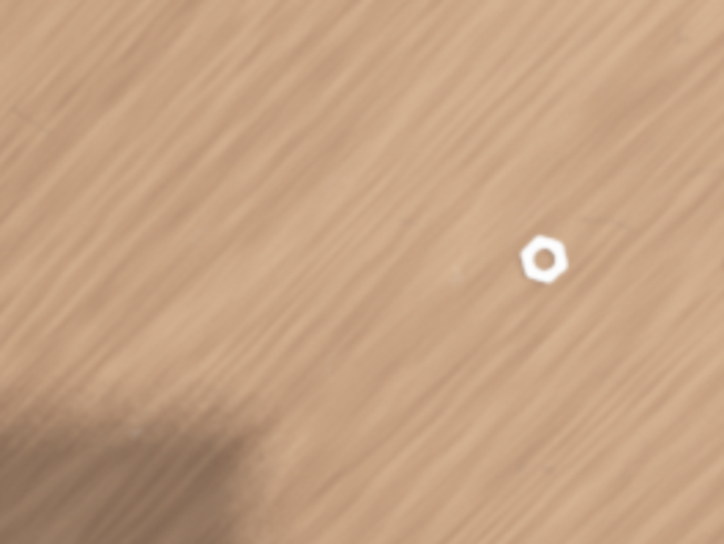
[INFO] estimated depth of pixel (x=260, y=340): 0.384 m
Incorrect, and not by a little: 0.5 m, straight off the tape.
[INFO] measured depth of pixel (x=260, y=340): 0.5 m
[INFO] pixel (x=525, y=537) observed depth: 0.486 m
